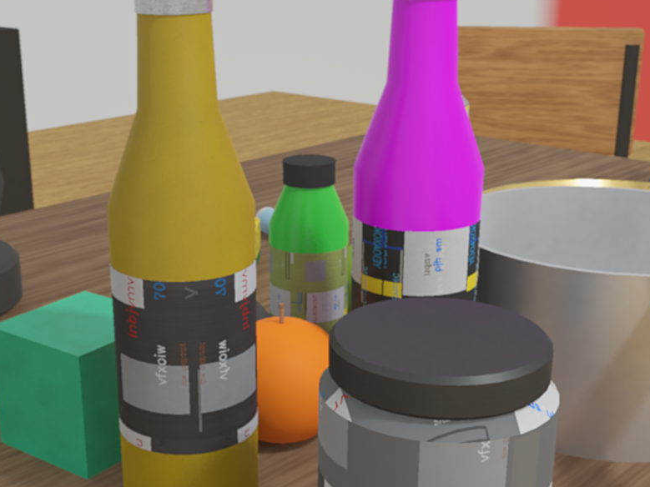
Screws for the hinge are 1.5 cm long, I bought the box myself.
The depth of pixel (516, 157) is 115.6 cm.
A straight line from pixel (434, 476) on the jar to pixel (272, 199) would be 66.5 cm long.
